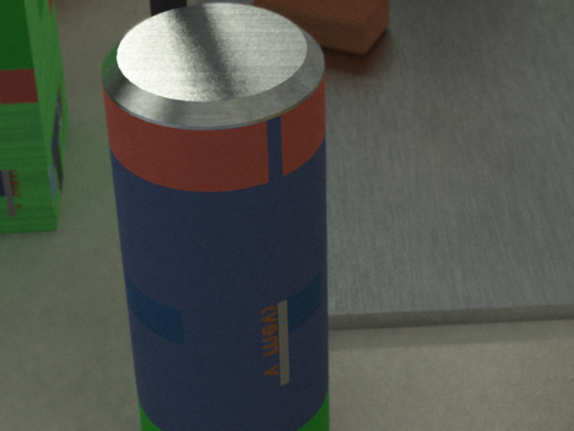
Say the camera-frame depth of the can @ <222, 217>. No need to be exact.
Maybe 36 cm.
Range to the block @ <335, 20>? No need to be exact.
The camera is 60 cm from the block @ <335, 20>.
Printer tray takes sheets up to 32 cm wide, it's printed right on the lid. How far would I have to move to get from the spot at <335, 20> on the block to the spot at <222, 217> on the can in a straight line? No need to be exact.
About 25 cm, straight-line.
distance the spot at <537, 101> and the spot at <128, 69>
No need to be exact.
Roughly 25 cm in a straight line.
